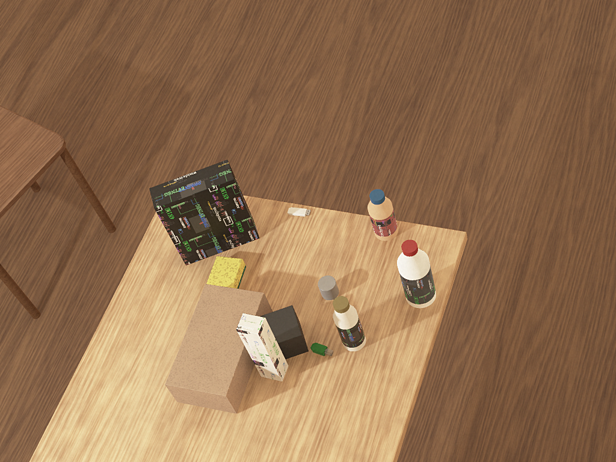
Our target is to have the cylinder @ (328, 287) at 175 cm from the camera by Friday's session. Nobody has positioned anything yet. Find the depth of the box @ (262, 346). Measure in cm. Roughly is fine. about 193 cm
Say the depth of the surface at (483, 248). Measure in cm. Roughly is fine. about 316 cm
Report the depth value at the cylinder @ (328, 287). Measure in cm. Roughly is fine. about 210 cm
